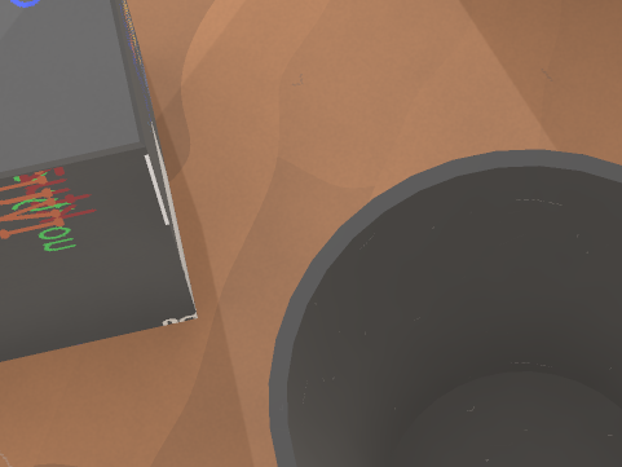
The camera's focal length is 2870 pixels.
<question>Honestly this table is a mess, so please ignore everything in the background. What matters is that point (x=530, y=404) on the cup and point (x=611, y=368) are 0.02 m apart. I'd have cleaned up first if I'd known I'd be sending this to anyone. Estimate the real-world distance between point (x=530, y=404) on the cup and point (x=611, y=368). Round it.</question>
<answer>Point (x=530, y=404) on the cup and point (x=611, y=368) are 0.02 m apart.</answer>
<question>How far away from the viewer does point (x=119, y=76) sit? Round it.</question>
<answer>The depth of point (x=119, y=76) is 0.49 m.</answer>
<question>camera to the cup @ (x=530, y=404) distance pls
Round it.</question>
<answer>The z-distance from the camera to the cup @ (x=530, y=404) is 0.56 m.</answer>
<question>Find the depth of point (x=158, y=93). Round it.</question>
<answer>The depth of point (x=158, y=93) is 0.6 m.</answer>
